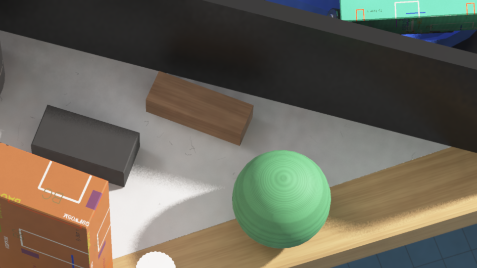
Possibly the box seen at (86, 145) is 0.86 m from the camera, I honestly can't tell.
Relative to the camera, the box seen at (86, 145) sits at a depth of 1.46 m.
